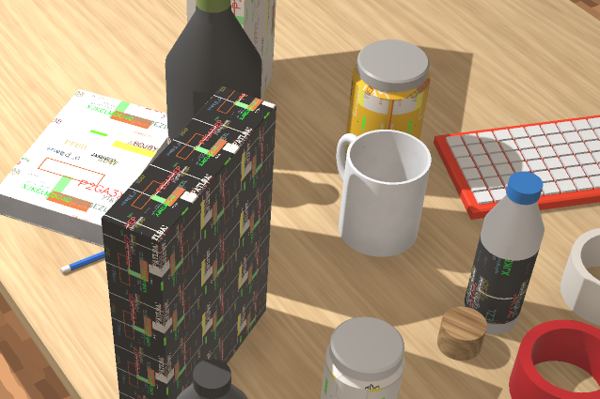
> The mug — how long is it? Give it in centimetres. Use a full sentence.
The span of the mug along its longest direction is 13.1 centimeters.
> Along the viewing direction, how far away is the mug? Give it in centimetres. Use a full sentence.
Measured from the camera, the mug is 114.7 centimeters away.
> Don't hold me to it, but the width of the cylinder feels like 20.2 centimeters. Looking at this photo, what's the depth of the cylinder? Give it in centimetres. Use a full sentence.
The cylinder sits 109.1 centimeters from the camera.
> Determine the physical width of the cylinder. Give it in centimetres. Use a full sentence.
Measured across, the cylinder comes to 4.2 centimeters.
